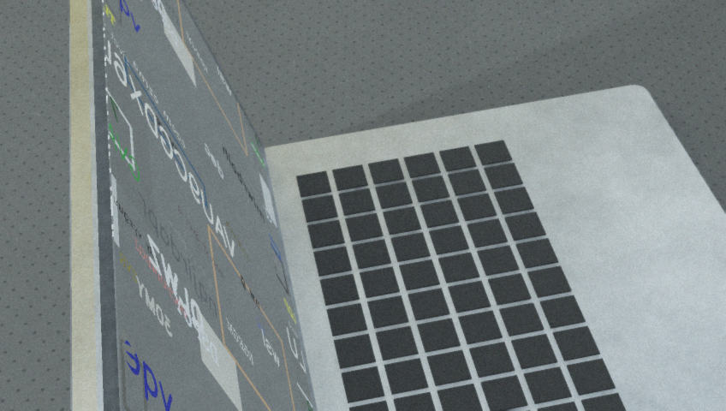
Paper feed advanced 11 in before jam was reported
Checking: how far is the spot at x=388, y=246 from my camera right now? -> 21.6 in.
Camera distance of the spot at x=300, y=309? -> 20.6 in.
